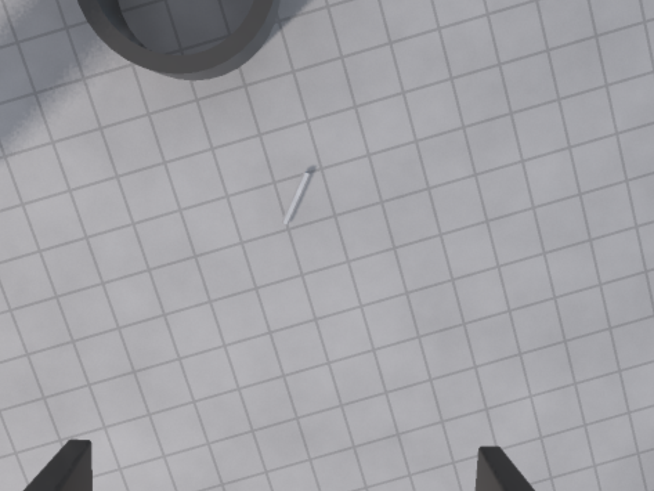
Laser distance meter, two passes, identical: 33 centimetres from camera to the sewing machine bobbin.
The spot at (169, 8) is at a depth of 37 centimetres.
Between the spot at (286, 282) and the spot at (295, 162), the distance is 7 centimetres.
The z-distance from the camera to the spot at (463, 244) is 39 centimetres.
